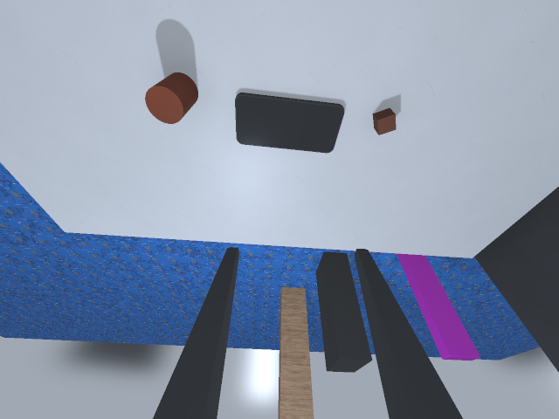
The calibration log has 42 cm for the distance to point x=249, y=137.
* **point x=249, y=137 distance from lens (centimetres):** 42
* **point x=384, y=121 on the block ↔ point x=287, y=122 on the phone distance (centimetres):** 17
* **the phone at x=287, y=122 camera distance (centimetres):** 40
